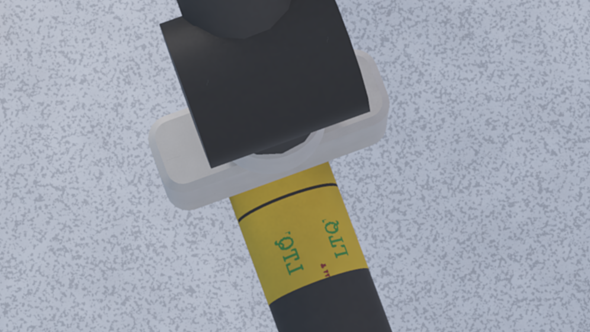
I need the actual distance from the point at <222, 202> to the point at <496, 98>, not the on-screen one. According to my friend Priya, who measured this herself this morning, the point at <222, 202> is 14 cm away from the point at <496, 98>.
That's given as 14 cm.
